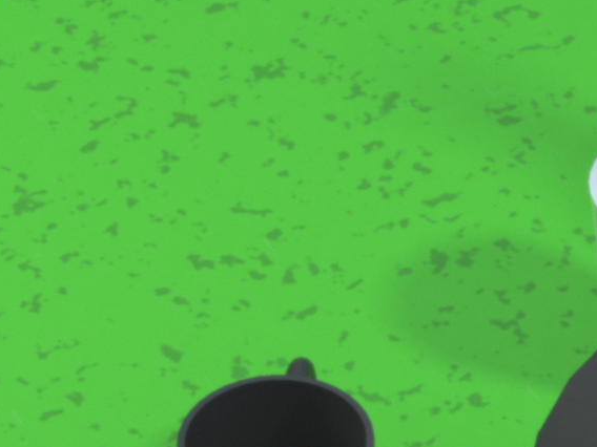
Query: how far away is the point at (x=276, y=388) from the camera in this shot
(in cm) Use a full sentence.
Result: The camera sees the point at (x=276, y=388) at a depth of 118.5 centimeters.
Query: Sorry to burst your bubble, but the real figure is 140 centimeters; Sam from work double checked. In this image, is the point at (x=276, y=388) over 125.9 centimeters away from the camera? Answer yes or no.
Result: Yes
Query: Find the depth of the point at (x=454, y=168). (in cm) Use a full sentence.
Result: The point at (x=454, y=168) has a depth from the camera of 167.3 centimeters.
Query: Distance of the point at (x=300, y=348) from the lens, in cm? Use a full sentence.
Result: Seen from the camera, the point at (x=300, y=348) lies at a depth of 155.6 centimeters.
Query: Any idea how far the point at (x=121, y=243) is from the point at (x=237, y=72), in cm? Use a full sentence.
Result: The straight-line distance between the point at (x=121, y=243) and the point at (x=237, y=72) is 16.9 centimeters.
